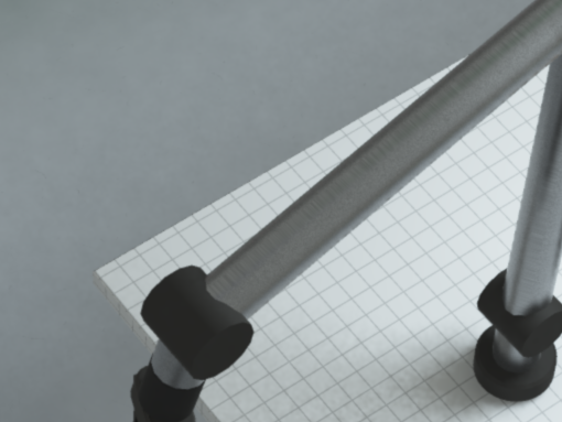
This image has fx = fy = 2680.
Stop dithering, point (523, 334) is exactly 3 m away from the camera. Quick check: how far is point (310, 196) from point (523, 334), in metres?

0.57

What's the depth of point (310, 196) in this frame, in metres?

2.51

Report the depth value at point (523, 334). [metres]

3

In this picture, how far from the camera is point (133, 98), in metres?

4.53

